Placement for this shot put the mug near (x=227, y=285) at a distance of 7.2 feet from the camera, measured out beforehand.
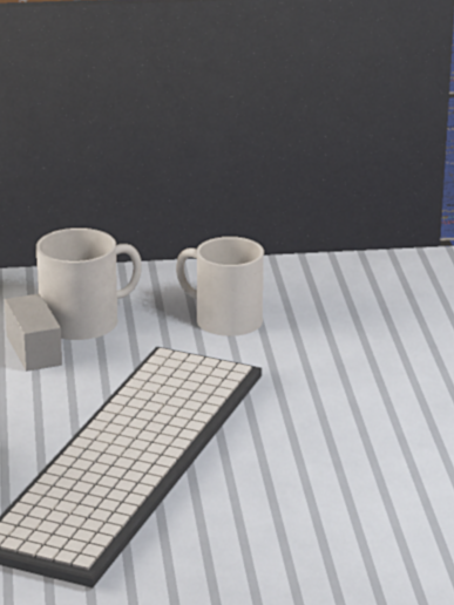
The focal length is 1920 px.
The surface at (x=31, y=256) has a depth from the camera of 8.7 feet.
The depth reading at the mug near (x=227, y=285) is 7.2 feet.
